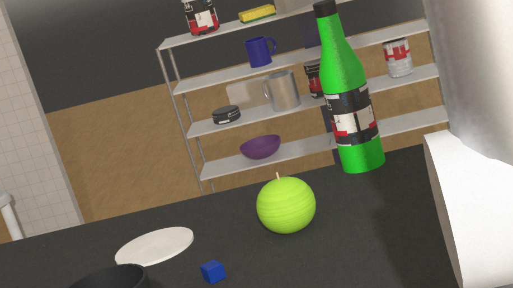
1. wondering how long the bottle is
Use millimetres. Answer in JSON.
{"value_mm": 234}
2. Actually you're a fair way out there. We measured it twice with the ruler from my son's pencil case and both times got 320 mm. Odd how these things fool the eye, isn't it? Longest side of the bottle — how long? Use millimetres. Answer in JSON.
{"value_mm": 320}
